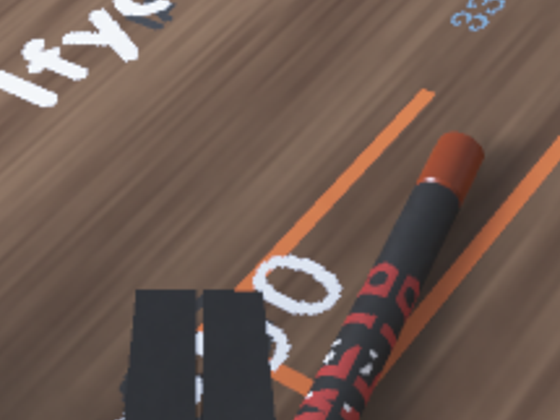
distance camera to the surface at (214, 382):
12.7 cm
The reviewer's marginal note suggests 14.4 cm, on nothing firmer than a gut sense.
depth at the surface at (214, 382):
12.7 cm
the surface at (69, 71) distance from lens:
28.2 cm
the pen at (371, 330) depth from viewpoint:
20.8 cm
